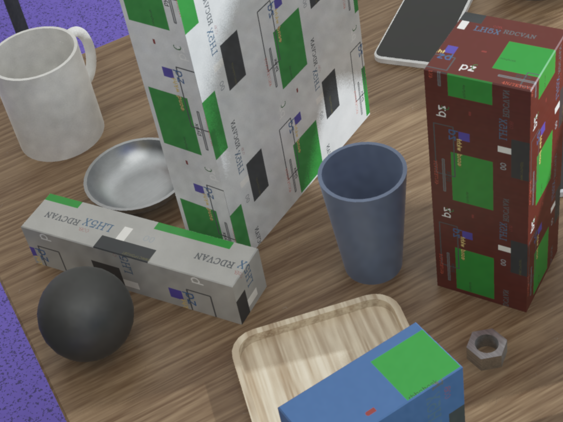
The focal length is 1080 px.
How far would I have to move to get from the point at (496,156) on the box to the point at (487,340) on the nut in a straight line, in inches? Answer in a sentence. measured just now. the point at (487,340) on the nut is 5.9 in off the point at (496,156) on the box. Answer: I get 5.9 in.
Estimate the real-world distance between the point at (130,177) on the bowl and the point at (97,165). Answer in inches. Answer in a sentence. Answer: It comes to 1.2 in.
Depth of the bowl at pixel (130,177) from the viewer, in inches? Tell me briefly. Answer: 38.6 in from the camera.
